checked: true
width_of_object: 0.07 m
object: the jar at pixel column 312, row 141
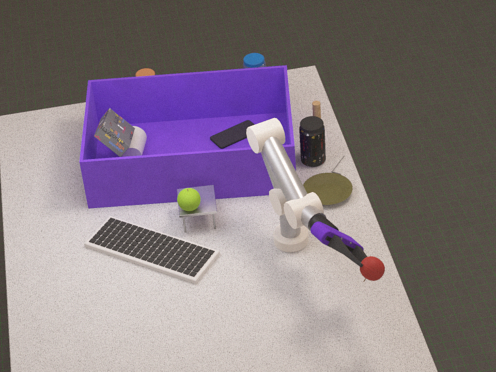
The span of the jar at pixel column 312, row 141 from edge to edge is 0.07 m.
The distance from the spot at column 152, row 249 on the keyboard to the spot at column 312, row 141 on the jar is 0.54 m.
